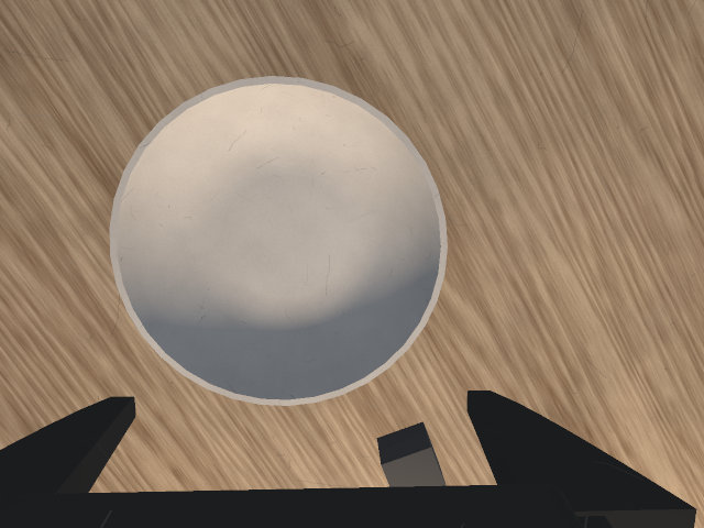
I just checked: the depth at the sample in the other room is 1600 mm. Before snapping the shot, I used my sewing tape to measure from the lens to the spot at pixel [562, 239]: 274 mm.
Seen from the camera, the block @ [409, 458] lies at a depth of 270 mm.
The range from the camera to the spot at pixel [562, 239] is 274 mm.
